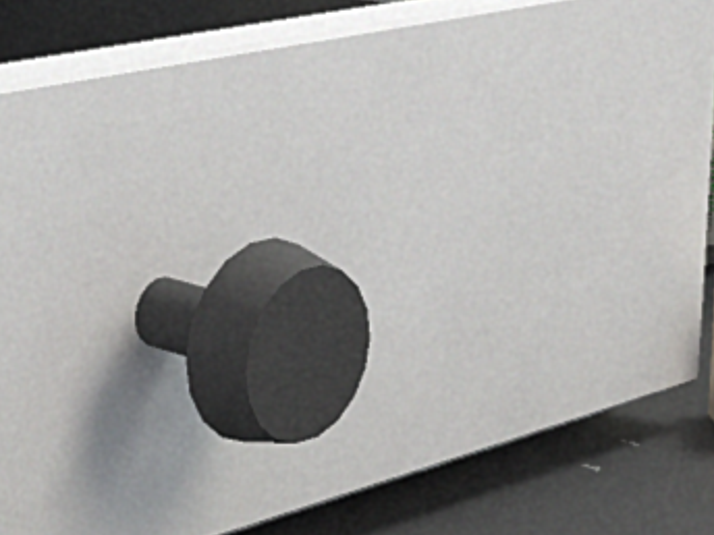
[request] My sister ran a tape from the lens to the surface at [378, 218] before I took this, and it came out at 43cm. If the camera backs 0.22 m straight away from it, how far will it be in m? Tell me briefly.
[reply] Going by the figure you gave, it's 0.65 m.
